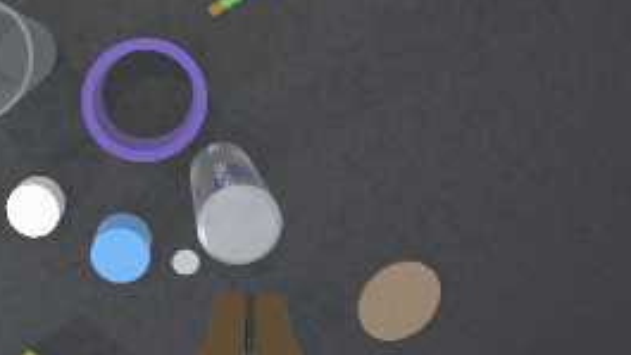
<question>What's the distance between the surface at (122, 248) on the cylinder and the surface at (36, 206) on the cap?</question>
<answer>Just about 0.081 m.</answer>
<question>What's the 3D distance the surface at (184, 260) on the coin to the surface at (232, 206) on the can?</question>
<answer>That's roughly 0.166 m.</answer>
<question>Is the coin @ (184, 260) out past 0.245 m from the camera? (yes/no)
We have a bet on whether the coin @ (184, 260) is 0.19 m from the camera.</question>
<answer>yes</answer>
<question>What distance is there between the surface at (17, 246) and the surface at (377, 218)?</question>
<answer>The distance is about 0.338 m.</answer>
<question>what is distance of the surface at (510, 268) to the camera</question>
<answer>Roughly 0.544 m from the viewpoint.</answer>
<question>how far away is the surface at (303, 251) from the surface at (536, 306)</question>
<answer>About 0.325 m, straight-line.</answer>
